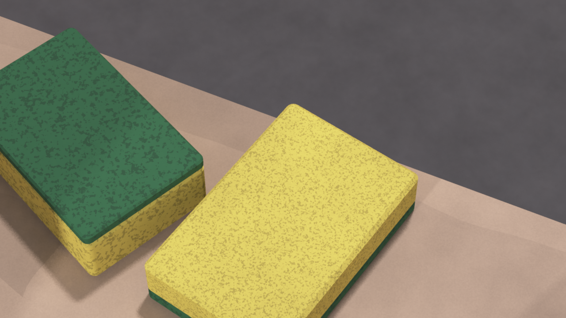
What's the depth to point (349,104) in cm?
approximately 172 centimetres
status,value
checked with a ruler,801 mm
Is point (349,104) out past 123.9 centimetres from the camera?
no
